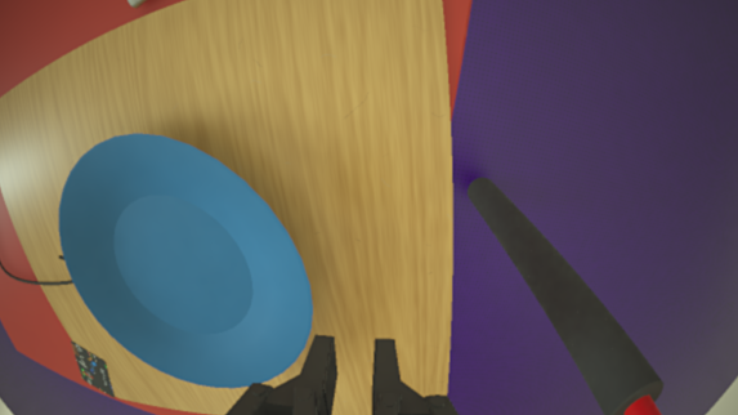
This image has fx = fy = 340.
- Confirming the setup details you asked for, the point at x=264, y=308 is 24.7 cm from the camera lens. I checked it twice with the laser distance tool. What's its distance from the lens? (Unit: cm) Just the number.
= 24.7
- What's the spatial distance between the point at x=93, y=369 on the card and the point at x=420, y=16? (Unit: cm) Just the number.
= 52.8
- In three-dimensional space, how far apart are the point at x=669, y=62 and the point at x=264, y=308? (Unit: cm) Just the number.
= 155.7
